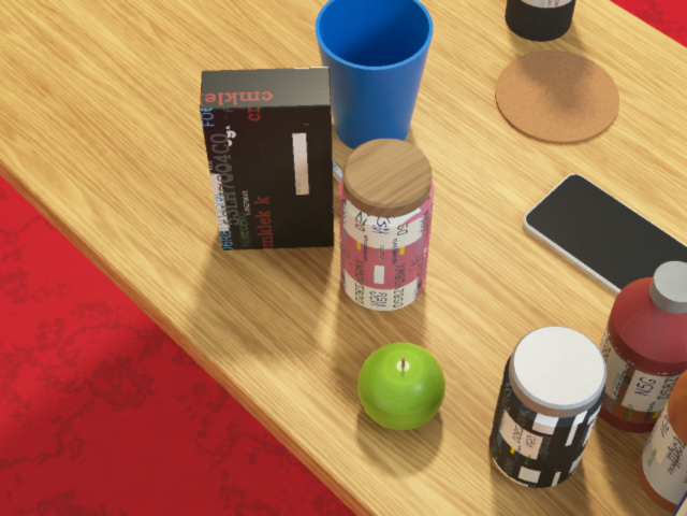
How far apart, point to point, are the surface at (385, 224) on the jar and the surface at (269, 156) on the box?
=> roughly 99 millimetres
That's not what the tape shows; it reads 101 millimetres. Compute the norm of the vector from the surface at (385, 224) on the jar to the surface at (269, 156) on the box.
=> 101 millimetres
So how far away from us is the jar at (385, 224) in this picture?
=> roughly 775 millimetres
